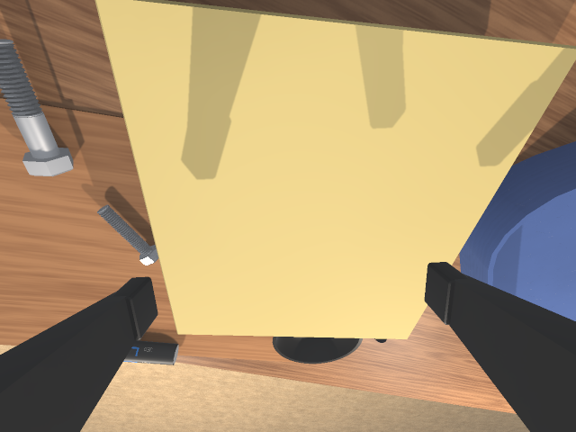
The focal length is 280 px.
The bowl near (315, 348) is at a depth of 263mm.
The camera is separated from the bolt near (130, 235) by 180mm.
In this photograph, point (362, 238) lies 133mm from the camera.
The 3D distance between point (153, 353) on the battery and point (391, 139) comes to 269mm.
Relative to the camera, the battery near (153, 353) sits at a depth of 254mm.
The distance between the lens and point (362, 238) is 133mm.
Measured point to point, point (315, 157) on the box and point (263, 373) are 291mm apart.
